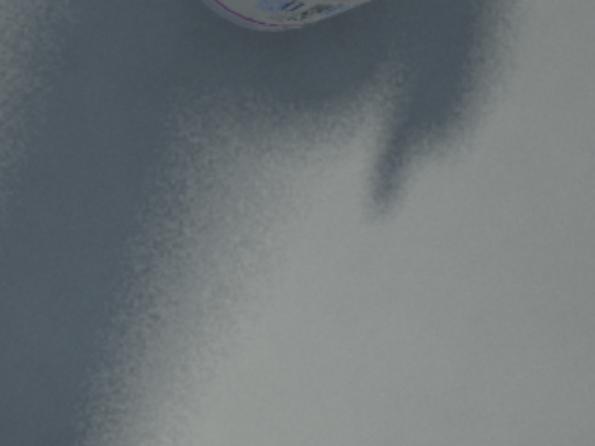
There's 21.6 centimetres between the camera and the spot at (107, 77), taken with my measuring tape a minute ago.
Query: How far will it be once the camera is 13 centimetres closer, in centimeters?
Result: 8.6
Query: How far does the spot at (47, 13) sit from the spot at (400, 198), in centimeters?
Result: 13.6
